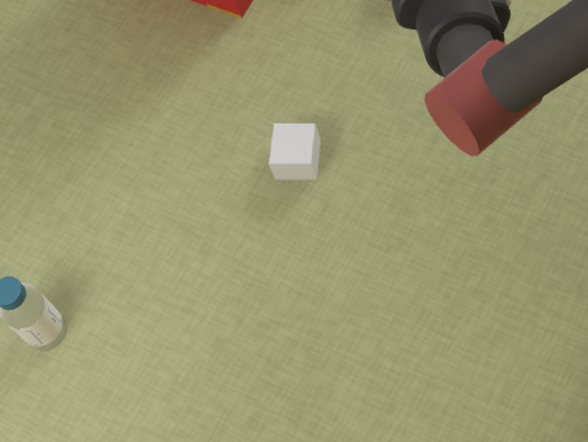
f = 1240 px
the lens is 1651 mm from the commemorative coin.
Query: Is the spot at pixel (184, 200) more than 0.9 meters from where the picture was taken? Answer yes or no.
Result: Yes.
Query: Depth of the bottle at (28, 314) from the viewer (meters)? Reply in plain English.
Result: The camera is 1.21 meters from the bottle at (28, 314).
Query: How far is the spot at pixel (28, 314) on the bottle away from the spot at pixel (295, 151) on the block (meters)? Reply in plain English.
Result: I get 0.32 meters.
